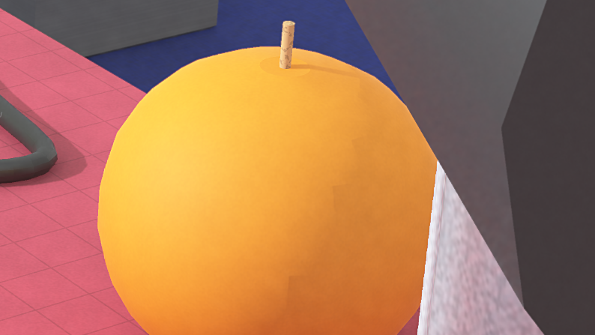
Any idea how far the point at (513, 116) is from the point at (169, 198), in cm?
28.6 cm
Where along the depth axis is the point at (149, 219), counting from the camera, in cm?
58.4 cm
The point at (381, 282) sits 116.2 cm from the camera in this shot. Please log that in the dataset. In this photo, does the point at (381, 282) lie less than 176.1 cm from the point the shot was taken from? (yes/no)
yes
